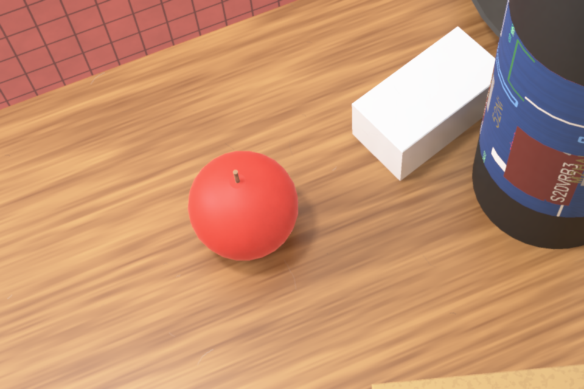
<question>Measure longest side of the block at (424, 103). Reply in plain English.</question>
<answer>About 0.088 metres, I think.</answer>
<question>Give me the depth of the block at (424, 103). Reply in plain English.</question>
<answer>0.538 metres from the camera.</answer>
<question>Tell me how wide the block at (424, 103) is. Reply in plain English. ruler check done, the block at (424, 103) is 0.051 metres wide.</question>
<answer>That's given as 0.051 metres.</answer>
